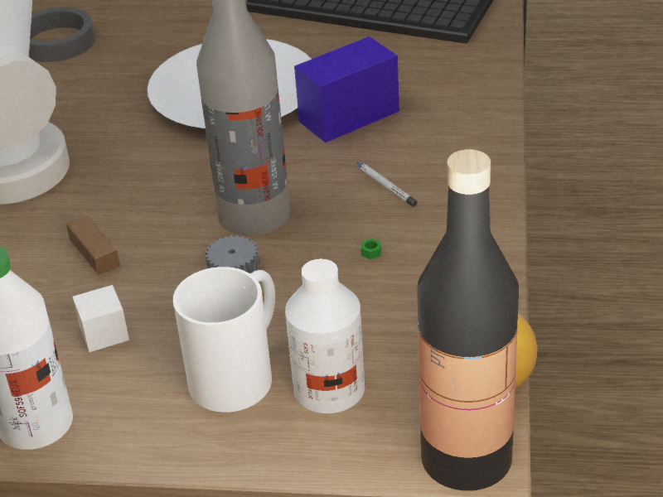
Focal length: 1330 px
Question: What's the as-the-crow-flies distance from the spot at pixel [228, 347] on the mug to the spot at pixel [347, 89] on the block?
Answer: 44.1 cm

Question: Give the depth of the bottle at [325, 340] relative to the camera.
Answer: 110.8 cm

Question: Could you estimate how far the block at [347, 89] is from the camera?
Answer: 146.5 cm

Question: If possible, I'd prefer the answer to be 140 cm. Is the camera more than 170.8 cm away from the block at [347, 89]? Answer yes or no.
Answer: no

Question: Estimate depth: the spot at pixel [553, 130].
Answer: 263 cm

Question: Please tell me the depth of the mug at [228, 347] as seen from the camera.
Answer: 112.3 cm

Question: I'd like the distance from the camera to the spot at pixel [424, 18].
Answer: 165.8 cm

